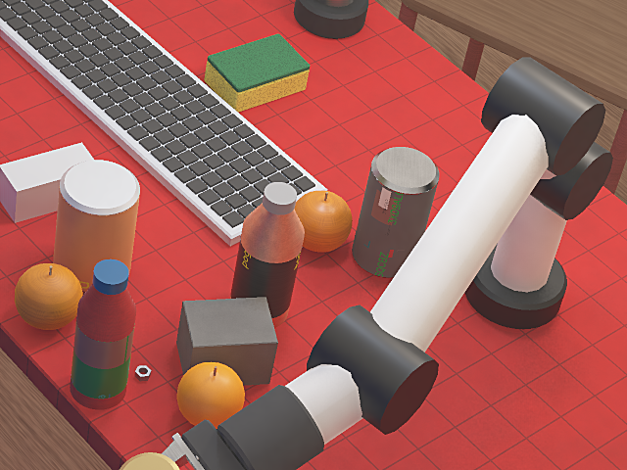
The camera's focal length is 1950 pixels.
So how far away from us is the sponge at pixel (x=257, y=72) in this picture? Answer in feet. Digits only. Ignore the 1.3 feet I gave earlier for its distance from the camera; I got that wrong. 6.8
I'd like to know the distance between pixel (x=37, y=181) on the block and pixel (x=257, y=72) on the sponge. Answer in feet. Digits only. 1
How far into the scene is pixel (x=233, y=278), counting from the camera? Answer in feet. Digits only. 6
